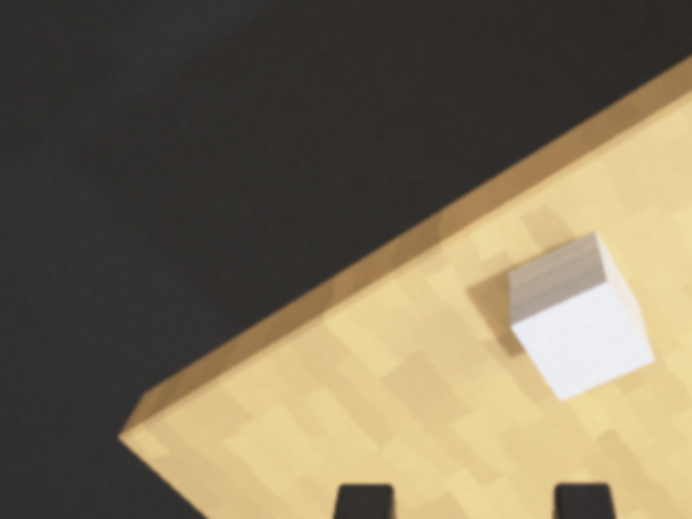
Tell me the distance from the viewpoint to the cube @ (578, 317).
23.7 centimetres

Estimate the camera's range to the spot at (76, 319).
144.9 centimetres

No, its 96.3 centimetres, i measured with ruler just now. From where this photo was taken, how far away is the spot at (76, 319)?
96.3 centimetres

